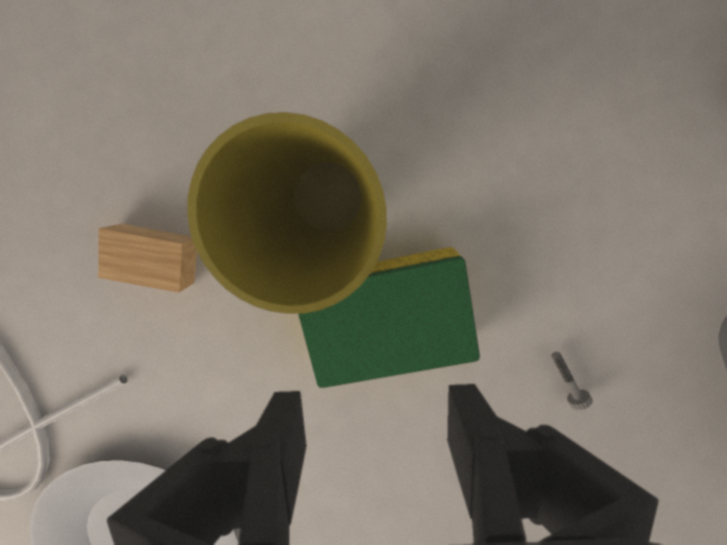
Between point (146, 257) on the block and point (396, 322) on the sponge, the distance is 14.9 centimetres.
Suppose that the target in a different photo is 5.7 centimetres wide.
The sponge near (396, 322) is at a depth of 22 centimetres.
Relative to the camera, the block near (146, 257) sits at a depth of 22.8 centimetres.
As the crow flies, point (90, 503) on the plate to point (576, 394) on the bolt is 35.6 centimetres.
